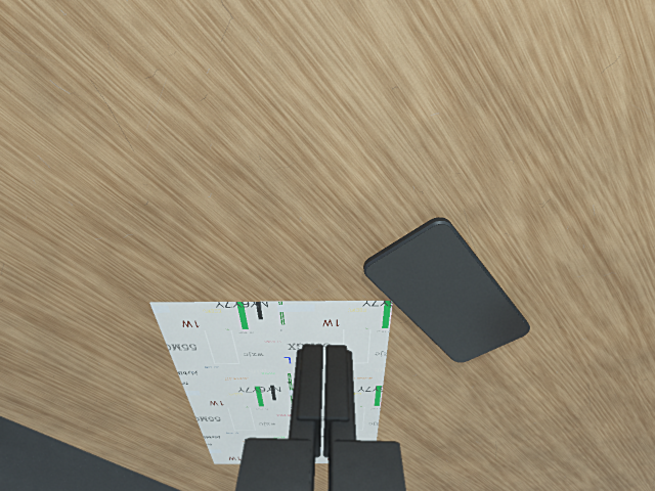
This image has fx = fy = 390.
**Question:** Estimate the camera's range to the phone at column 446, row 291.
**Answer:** 317 mm.

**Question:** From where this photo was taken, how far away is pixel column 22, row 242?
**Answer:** 300 mm.

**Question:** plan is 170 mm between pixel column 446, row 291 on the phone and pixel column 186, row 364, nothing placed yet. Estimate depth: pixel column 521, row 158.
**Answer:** 256 mm.

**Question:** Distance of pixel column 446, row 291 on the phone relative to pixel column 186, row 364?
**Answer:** 261 mm.

